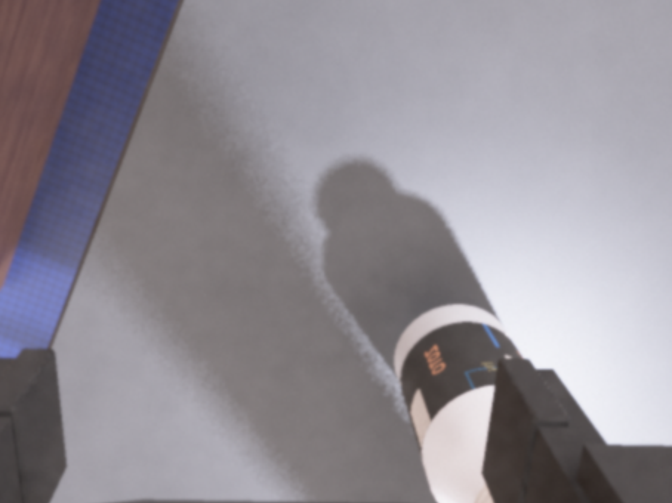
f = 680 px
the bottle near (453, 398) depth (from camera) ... 0.231 m.
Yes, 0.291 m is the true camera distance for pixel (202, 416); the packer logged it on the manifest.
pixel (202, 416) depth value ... 0.291 m.
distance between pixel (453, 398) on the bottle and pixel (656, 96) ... 0.134 m.
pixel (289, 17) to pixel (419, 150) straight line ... 0.067 m.
